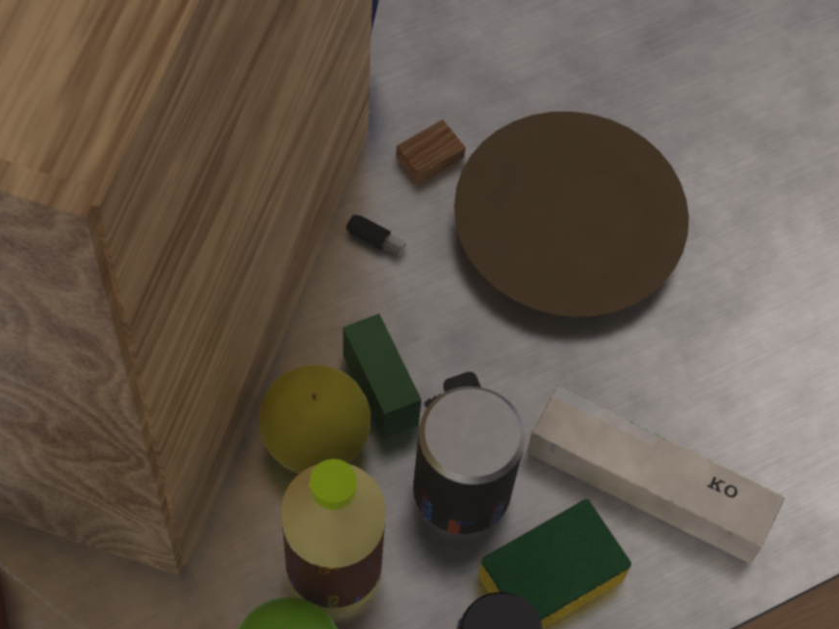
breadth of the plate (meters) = 0.186
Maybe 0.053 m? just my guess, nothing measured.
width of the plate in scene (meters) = 0.186
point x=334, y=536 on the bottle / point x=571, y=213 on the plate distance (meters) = 0.398
